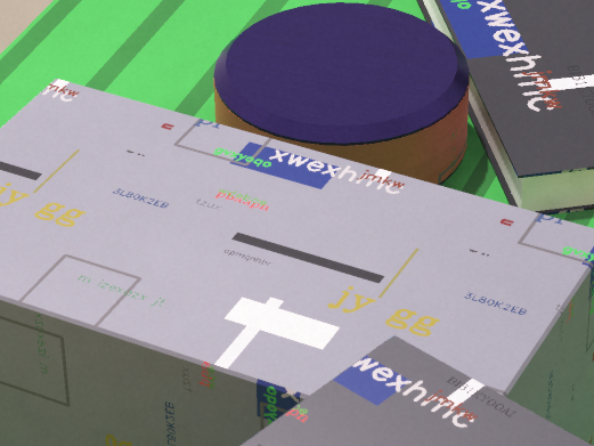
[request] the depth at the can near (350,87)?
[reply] Around 28.5 inches
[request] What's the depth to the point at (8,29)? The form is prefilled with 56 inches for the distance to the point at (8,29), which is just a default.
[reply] Around 55.2 inches
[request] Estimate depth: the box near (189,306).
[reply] Around 21.3 inches
